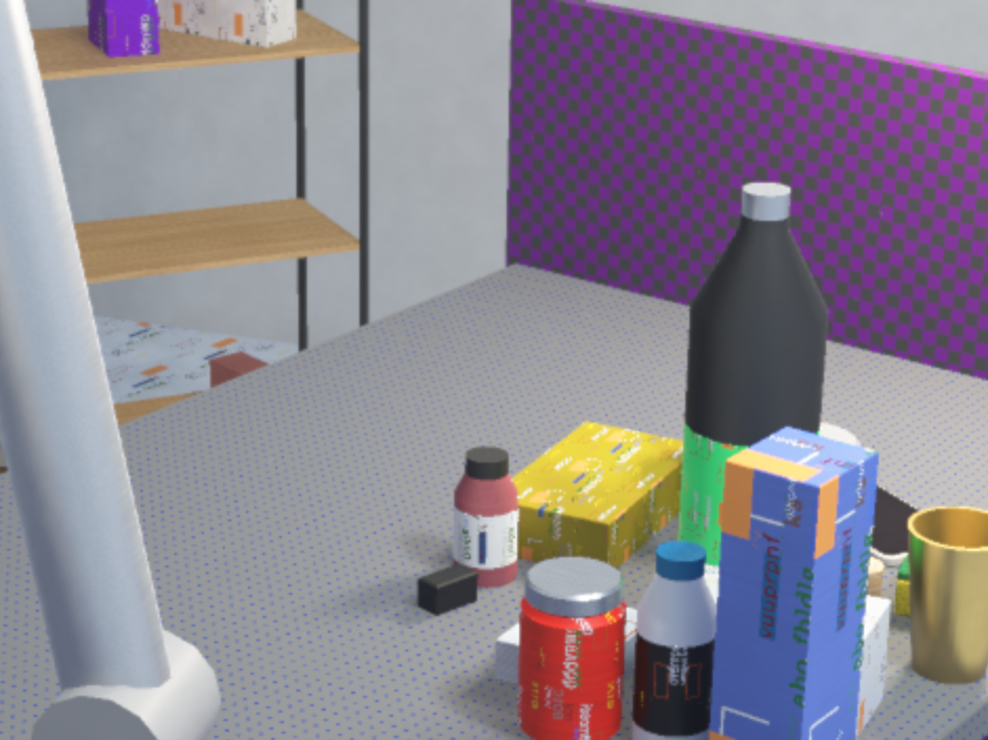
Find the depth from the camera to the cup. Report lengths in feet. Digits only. 5.4
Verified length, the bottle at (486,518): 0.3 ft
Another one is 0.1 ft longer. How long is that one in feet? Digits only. 0.4
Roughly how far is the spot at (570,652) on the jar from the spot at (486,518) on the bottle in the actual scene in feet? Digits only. 0.7
